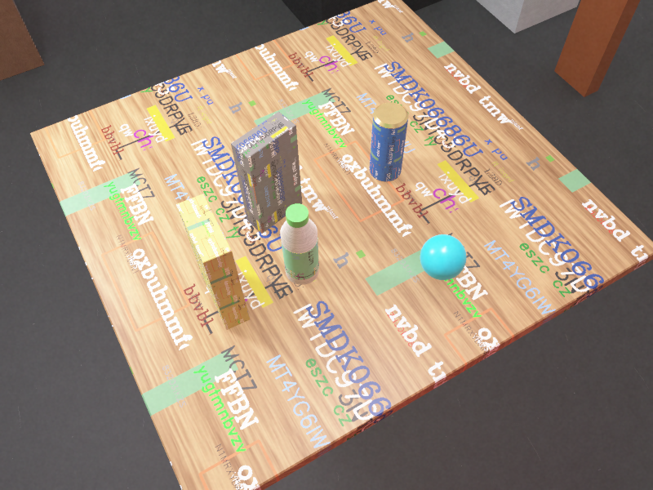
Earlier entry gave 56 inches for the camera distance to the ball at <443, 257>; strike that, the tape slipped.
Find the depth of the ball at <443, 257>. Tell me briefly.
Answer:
I'd estimate 34.3 inches.
